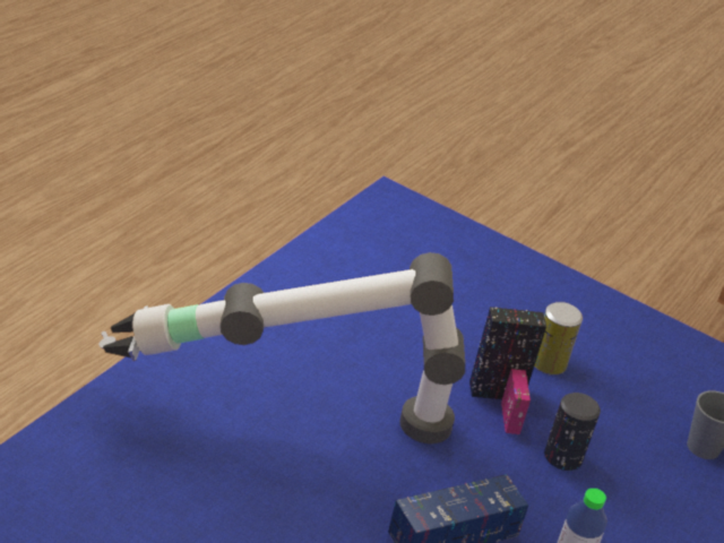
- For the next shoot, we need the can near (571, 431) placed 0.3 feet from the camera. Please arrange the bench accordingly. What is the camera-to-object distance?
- roughly 7.3 feet
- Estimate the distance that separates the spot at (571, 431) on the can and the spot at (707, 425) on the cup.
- roughly 0.8 feet
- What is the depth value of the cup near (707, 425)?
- roughly 7.5 feet
